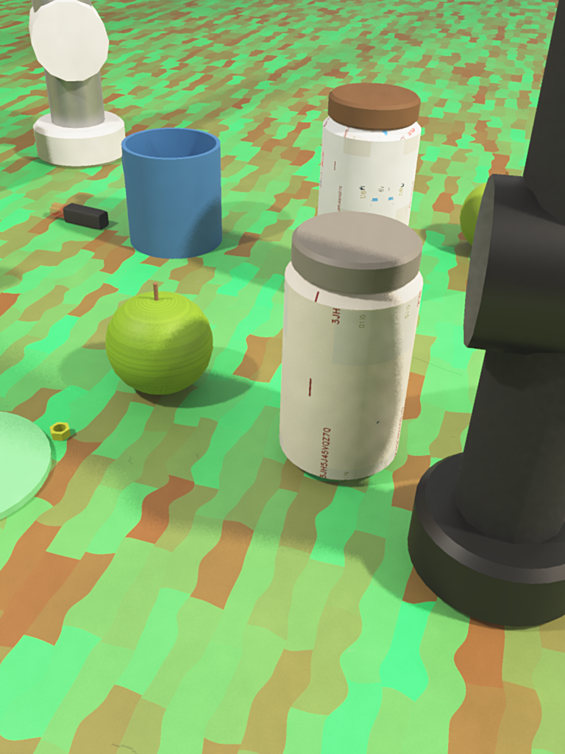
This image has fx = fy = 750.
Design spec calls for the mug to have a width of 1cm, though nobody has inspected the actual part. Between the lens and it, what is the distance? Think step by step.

Physical span ≈ 7.3 cm
Endpoints: (126, 194), (221, 192)
Span in pixels = √((221 - 126)² + (194 - 192)²) = 95 px
Depth = focal length × physical span / span in pixels = 750 × 7.3 / 95 = 57.6 cm
